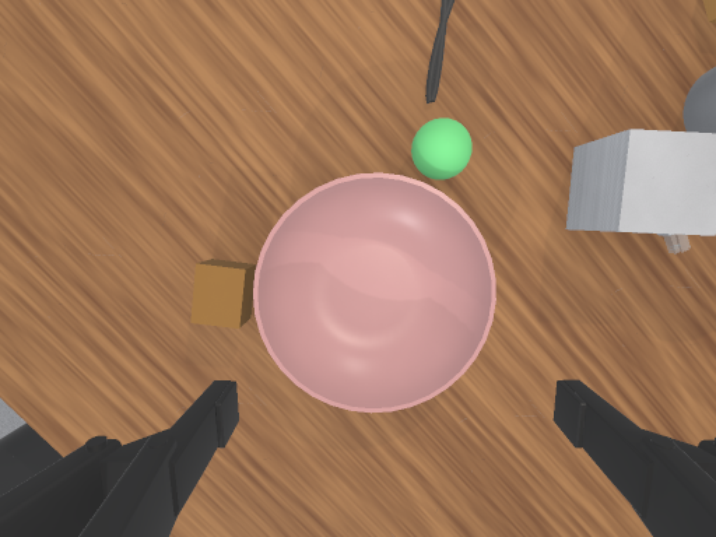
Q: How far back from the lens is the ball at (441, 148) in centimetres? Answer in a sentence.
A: Seen from the camera, the ball at (441, 148) lies at a depth of 25.5 centimeters.
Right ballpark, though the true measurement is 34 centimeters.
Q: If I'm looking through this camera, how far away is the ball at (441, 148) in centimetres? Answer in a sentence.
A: The z-distance from the camera to the ball at (441, 148) is 34 centimeters.
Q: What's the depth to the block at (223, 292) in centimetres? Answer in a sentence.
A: The range from the camera to the block at (223, 292) is 35.9 centimeters.
